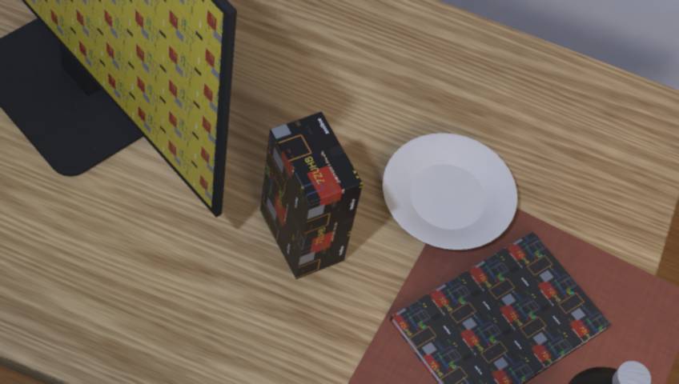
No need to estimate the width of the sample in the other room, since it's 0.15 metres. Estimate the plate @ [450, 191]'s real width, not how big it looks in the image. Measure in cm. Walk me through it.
Depth ≈ 157.9 cm
Endpoints: (389, 161), (510, 221)
Span in the image = √((510 - 389)² + (221 - 161)²) = 135 px
Focal length ≈ 1310 px
True span = depth · span in the image / focal length = 157.9 · 135 / 1310 = 16.3 cm
